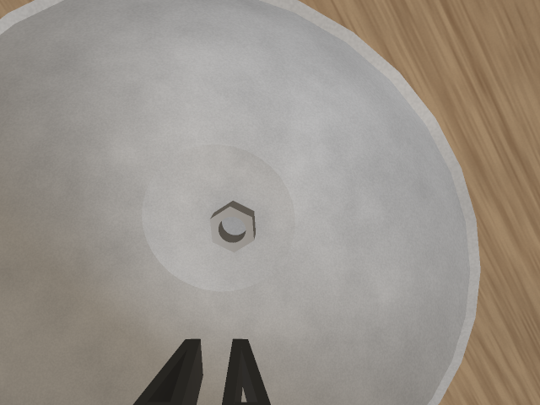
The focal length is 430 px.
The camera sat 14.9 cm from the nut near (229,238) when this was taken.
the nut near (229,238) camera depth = 14.9 cm
